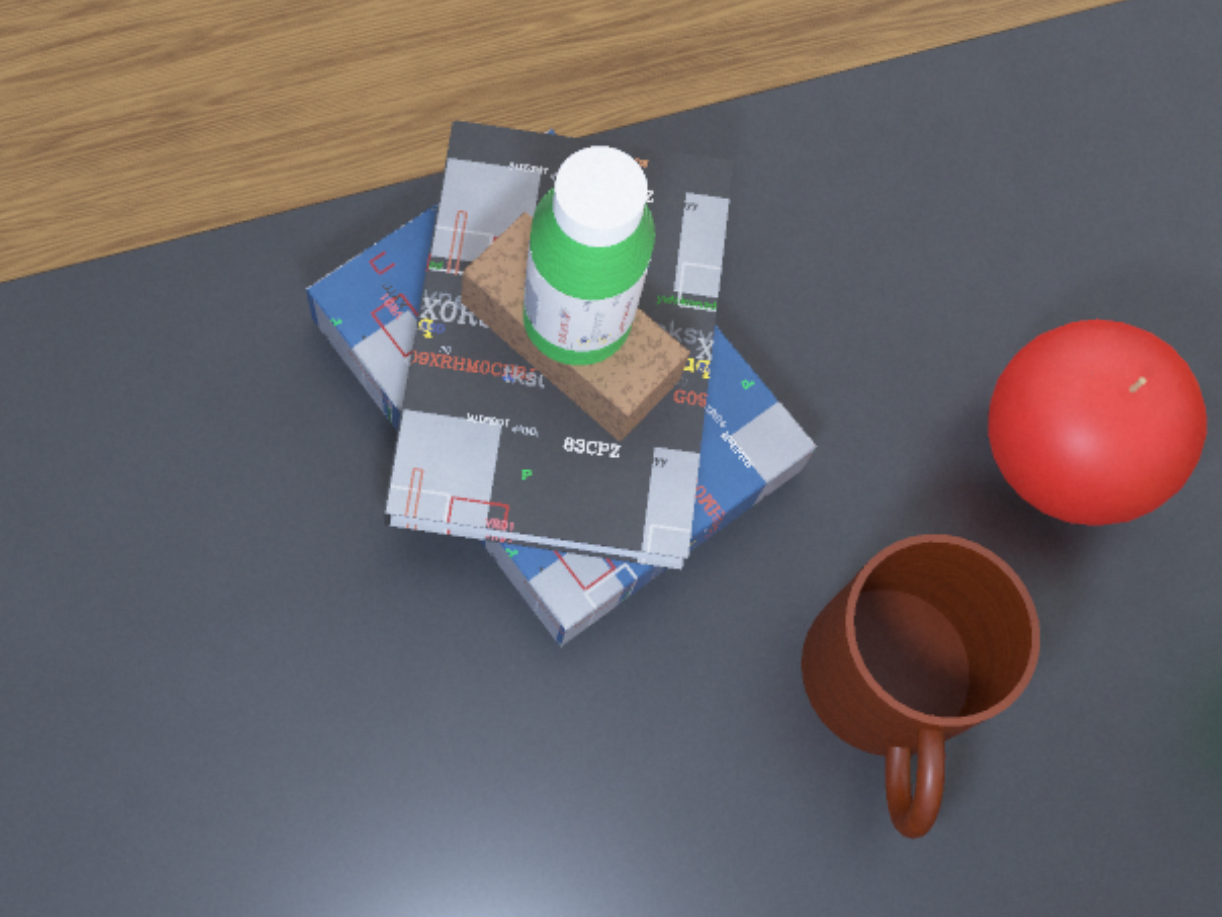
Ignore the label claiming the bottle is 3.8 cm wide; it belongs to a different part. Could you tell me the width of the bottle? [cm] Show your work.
Distance from the camera ≈ 55.8 cm
Edge pixels: (531, 244), (646, 267)
Apparent size = sqrt((646 - 531)^2 + (267 - 244)^2) = 117 px
Focal length ≈ 1640 px
Actual size = distance from the camera * apparent size / focal length = 55.8 * 117 / 1640 = 4.0 cm
